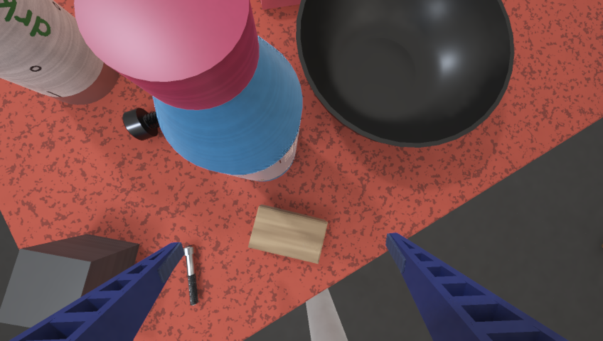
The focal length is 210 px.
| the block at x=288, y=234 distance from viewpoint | 153 mm |
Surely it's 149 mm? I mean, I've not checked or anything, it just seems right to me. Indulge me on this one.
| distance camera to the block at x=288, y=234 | 153 mm |
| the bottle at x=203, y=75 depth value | 37 mm |
